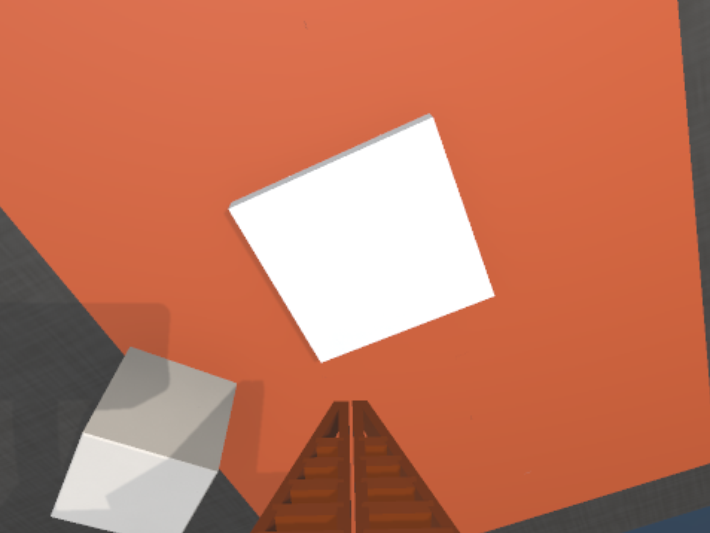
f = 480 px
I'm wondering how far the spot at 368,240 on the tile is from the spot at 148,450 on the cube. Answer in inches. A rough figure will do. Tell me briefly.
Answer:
5 in or so.
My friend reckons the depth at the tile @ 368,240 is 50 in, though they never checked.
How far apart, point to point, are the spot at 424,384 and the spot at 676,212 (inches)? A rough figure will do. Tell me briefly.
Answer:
6 in or so.
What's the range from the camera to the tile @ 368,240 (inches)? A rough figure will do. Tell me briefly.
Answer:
8 in.
